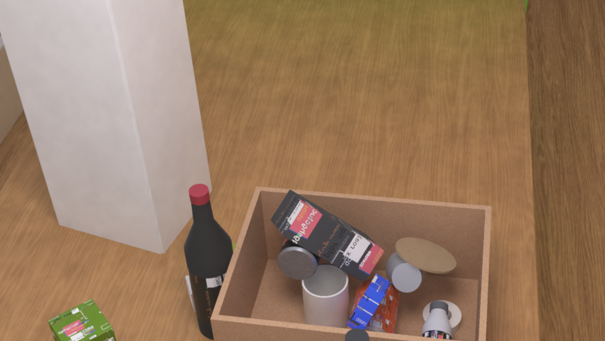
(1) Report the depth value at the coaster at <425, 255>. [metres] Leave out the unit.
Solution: 1.47
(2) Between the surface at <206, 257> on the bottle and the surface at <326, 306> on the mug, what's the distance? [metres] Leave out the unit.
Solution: 0.21
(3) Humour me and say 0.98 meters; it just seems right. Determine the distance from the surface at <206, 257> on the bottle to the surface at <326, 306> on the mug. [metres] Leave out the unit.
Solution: 0.21
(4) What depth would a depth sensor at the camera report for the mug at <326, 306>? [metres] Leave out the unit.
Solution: 1.47
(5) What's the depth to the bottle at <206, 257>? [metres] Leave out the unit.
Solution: 1.41
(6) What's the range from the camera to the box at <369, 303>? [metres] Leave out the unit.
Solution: 1.36
